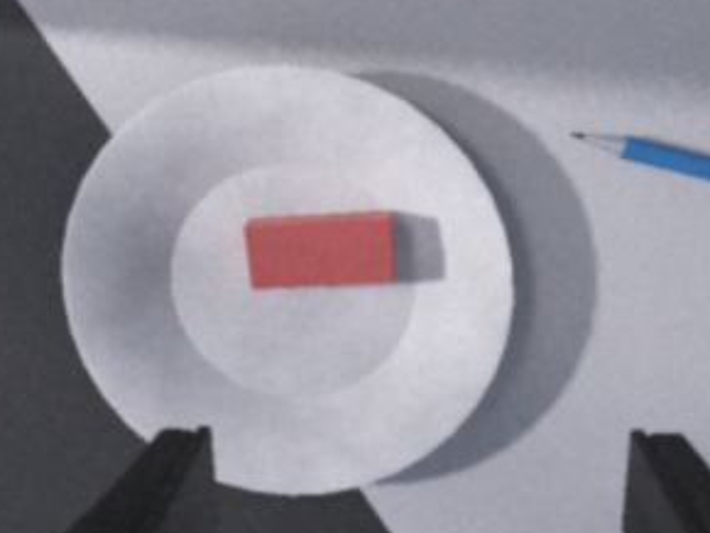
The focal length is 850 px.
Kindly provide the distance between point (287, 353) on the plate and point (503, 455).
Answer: 12 cm
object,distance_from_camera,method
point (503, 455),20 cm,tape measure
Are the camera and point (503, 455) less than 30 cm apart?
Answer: Yes
